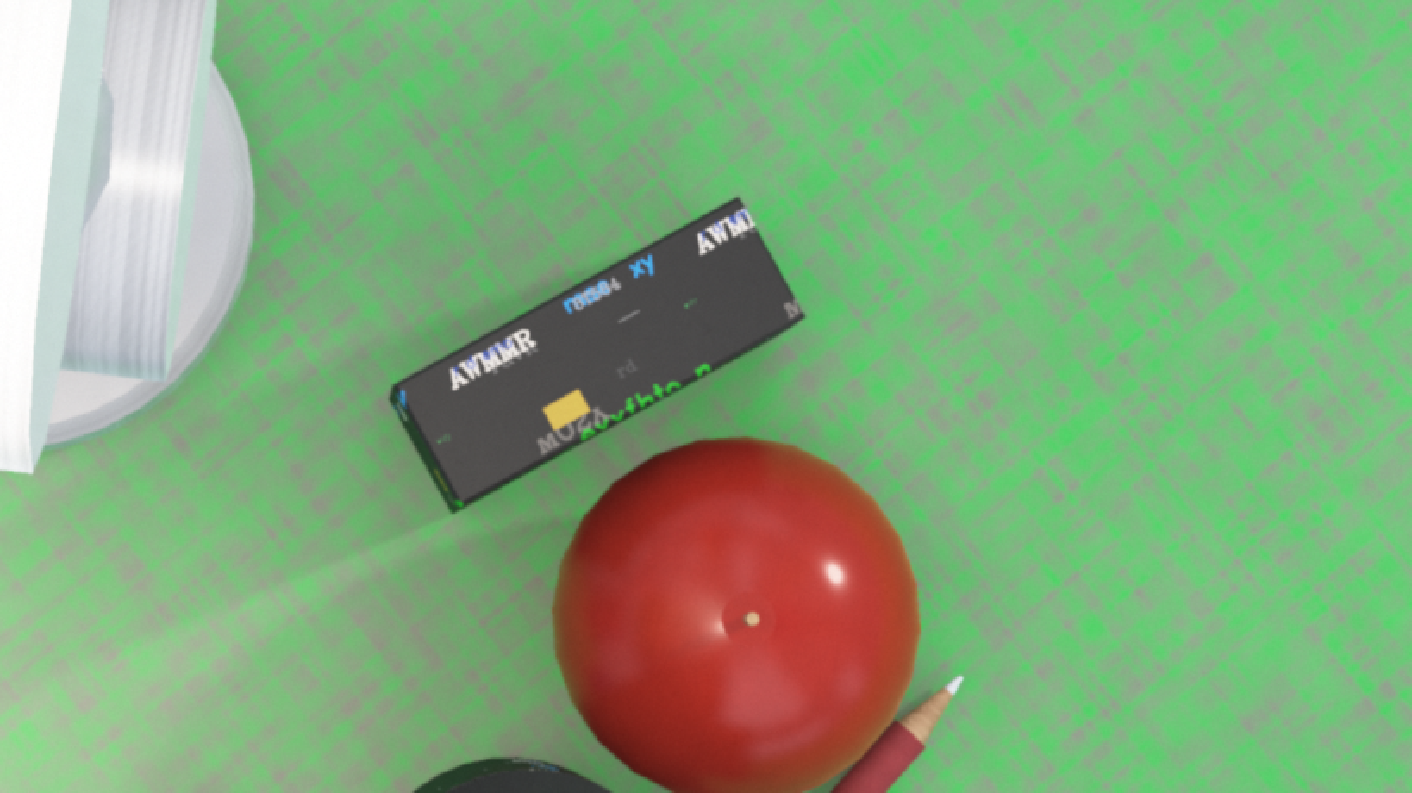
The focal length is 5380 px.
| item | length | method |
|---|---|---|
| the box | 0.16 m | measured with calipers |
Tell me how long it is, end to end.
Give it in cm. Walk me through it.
Real size ~ 16.0 cm (your figure)
There's nothing to calculate: the length is 16.0 cm.
